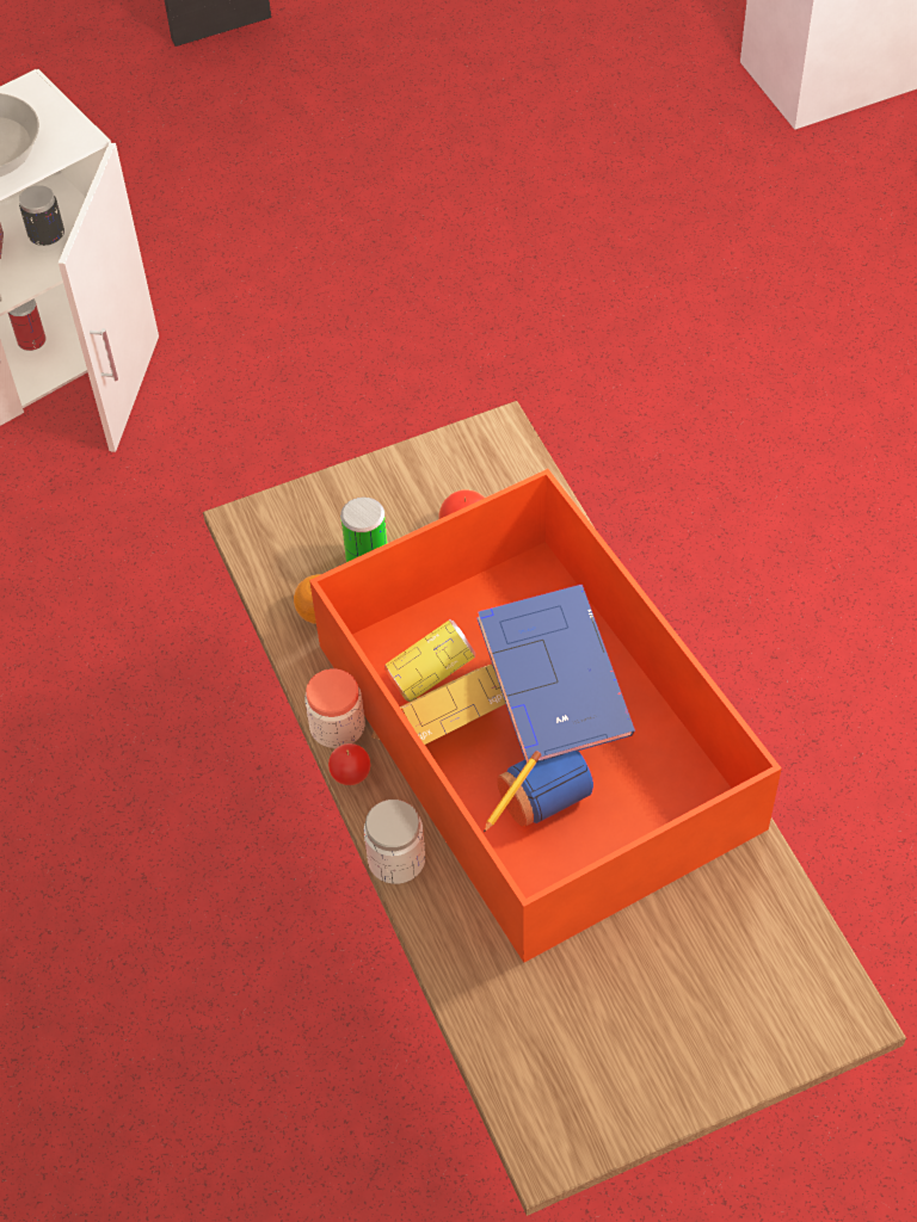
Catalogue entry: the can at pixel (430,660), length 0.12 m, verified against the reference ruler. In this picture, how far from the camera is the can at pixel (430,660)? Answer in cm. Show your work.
Actual span ≈ 12.0 cm (from the question)
Edges: (395, 684), (463, 637)
Span in the image = sqrt((463 - 395)^2 + (684 - 637)^2) = 83 px
Focal length ≈ 1950 px
Distance from the camera = focal length * actual span / span in the image = 1950 * 12.0 / 83 = 281.9 cm
